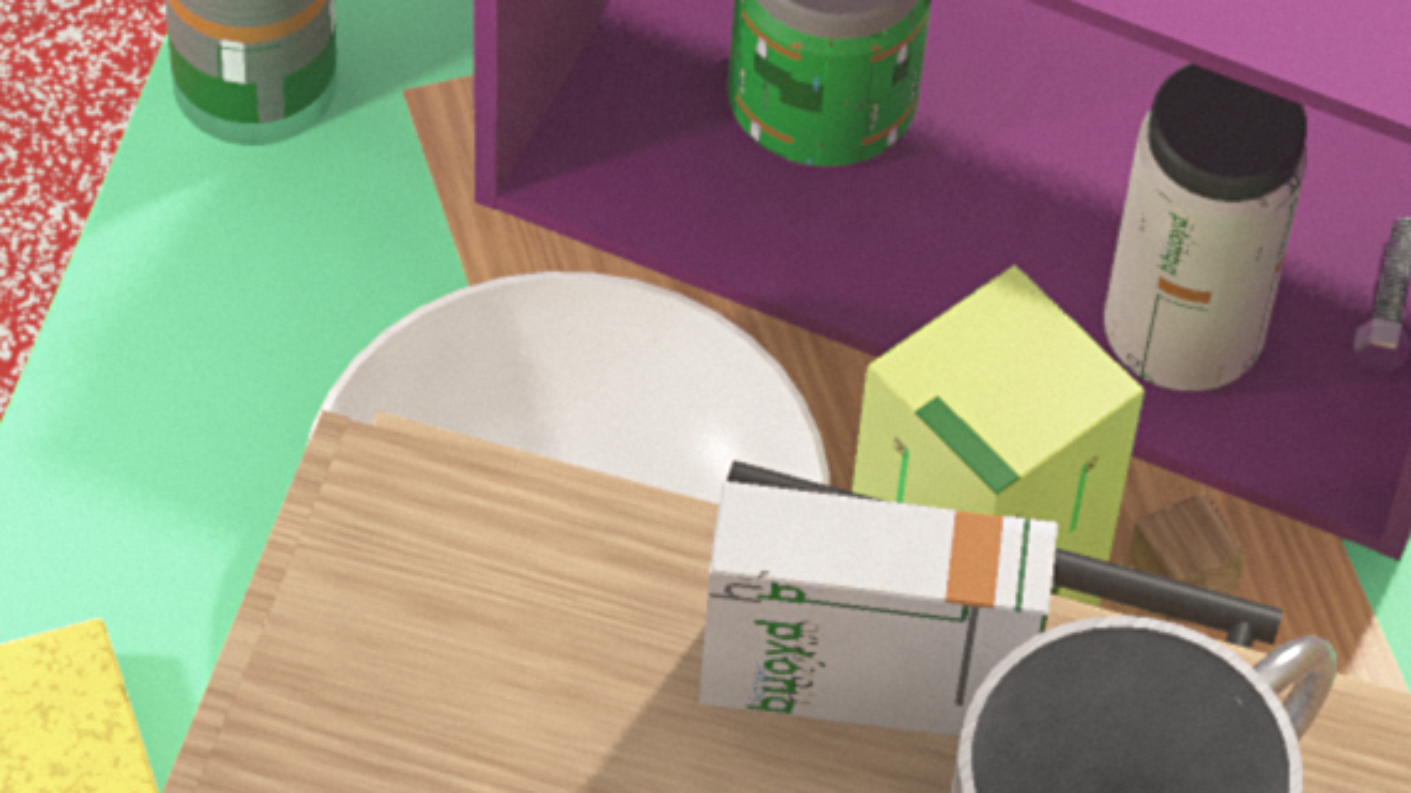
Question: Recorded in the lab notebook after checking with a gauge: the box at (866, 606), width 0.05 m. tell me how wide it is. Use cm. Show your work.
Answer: Actual size = 5.0 cm (your figure)
No estimate is needed, so the answer is 5.0 cm.
